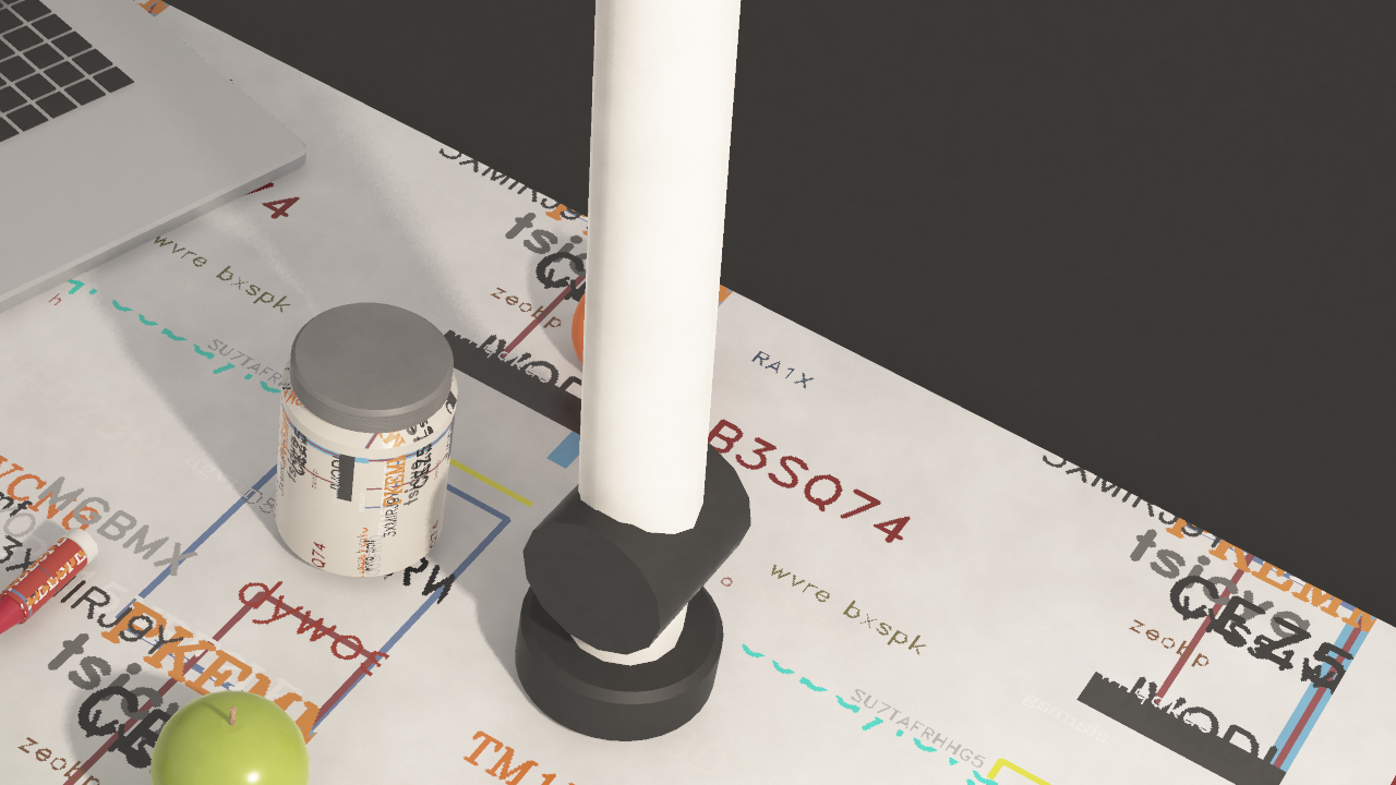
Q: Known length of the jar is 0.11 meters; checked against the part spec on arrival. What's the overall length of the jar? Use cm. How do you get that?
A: Real size: about 11.0 cm (from the question)
So the length is 11.0 cm.
